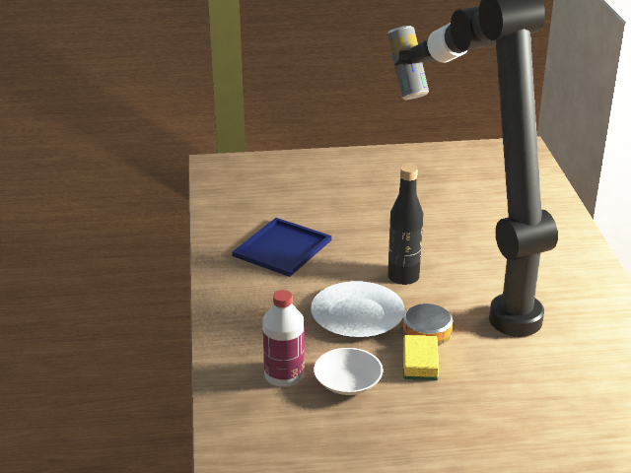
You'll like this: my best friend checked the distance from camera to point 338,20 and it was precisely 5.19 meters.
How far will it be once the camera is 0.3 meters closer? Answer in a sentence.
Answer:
It works out to 4.89 meters.
